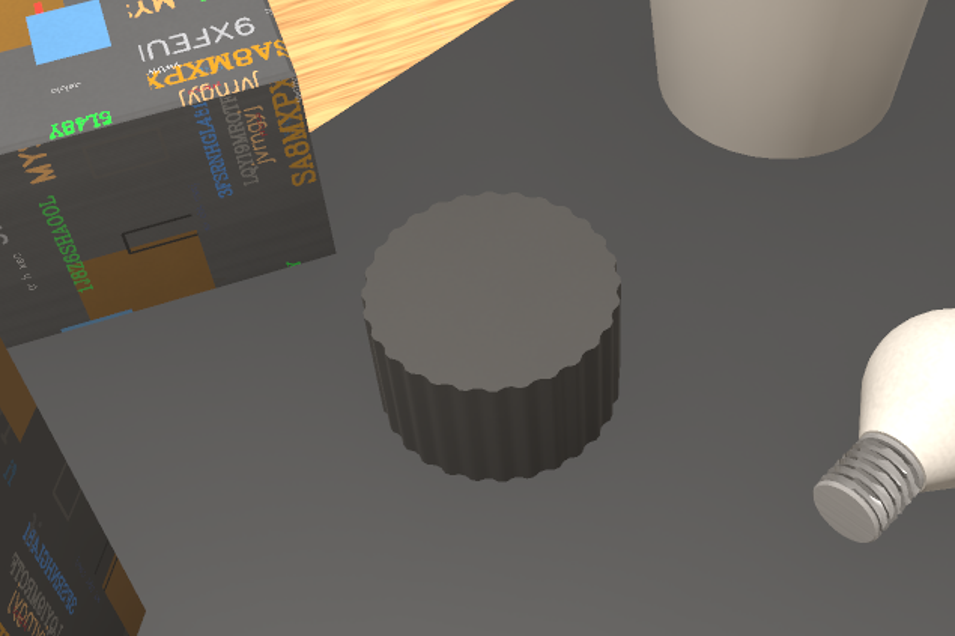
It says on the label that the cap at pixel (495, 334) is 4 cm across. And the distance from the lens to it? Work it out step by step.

Real span ≈ 4.0 cm (your figure)
Opposite edges: (369, 337), (618, 337)
Apparent span = 618 - 369 = 249 px
Focal length ≈ 1490 px
Distance from the camera = focal length * real span / apparent span = 1490 * 4.0 / 249 = 23.9 cm
